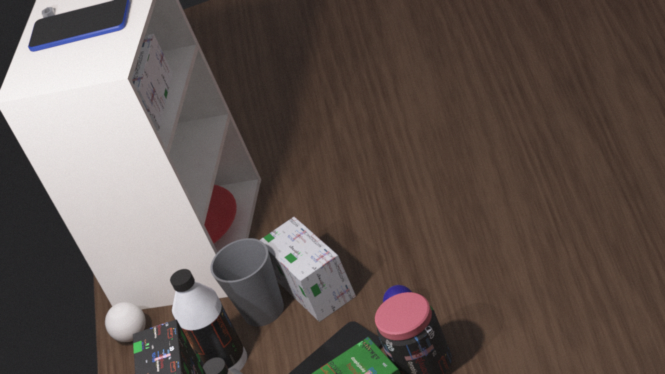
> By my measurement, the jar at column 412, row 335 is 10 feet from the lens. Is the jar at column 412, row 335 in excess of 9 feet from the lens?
yes
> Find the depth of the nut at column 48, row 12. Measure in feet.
approx. 11.1 feet
